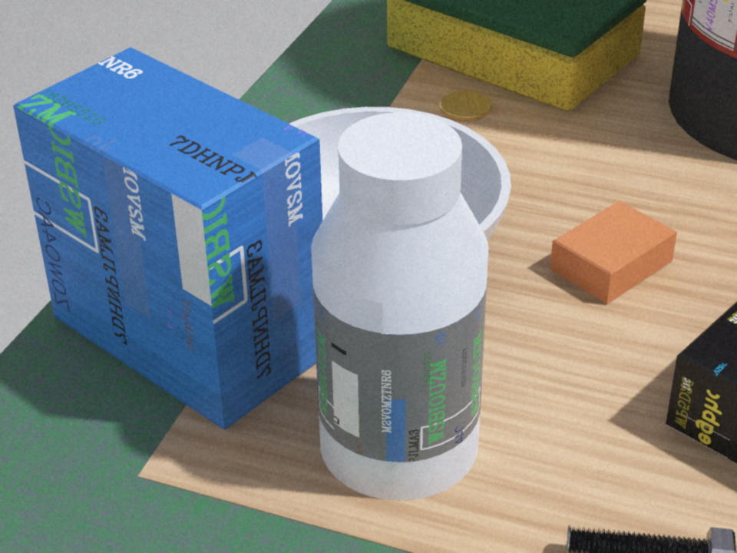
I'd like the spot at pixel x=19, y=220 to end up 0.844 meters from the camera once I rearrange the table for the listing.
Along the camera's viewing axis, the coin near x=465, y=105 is 0.542 meters out.
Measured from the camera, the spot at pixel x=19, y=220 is 2.031 meters away.
